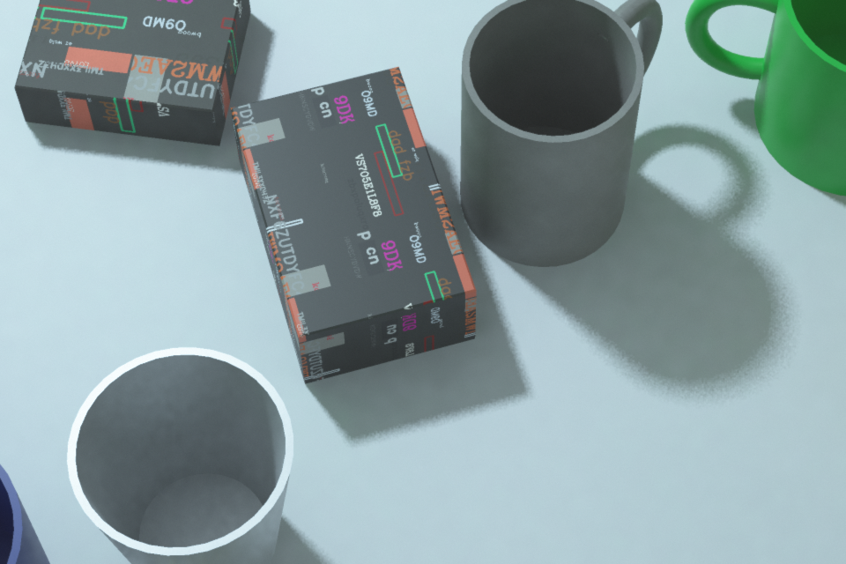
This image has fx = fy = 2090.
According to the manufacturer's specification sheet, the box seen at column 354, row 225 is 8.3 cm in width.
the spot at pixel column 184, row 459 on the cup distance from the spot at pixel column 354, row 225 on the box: 12.8 cm
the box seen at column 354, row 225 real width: 8.3 cm
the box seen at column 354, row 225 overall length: 13.2 cm
